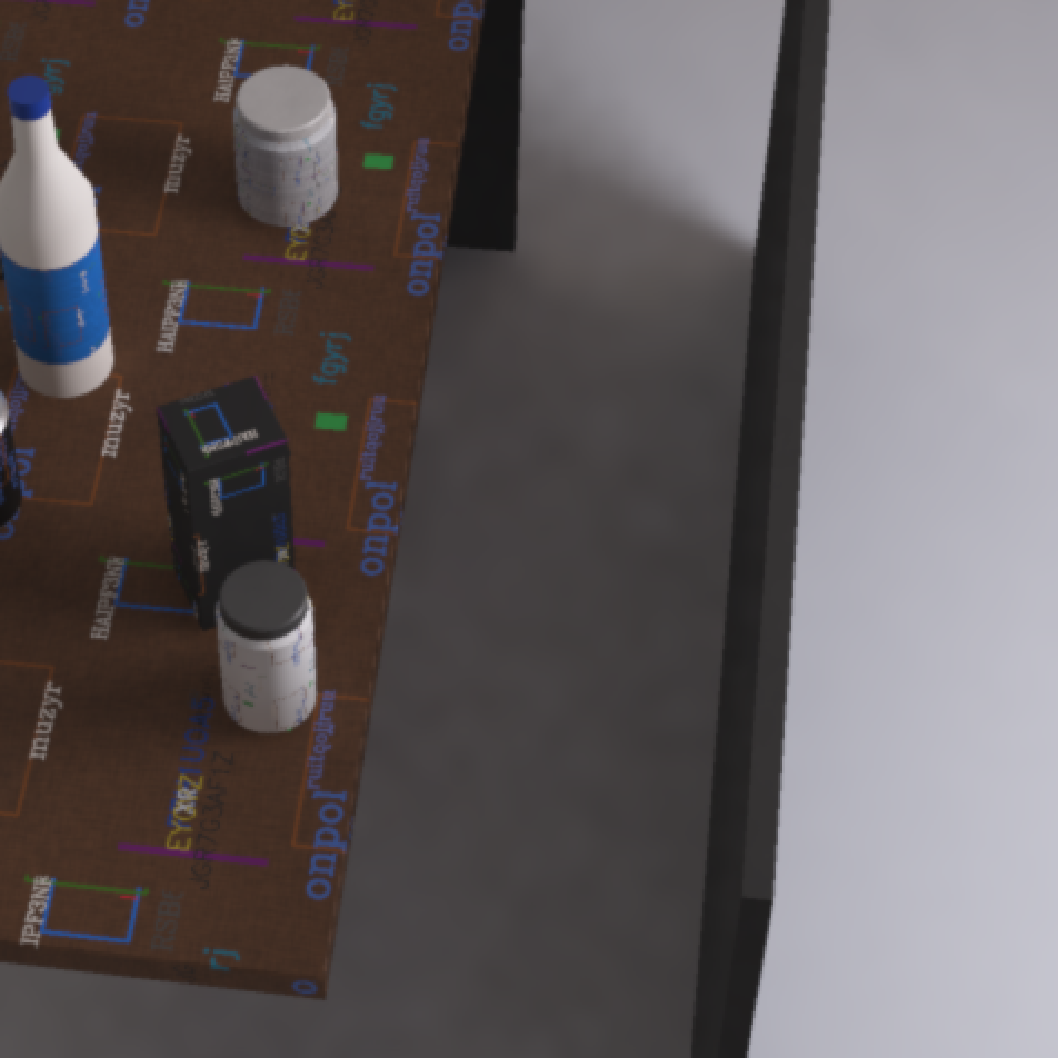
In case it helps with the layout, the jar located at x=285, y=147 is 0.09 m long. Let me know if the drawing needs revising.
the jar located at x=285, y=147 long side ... 0.09 m
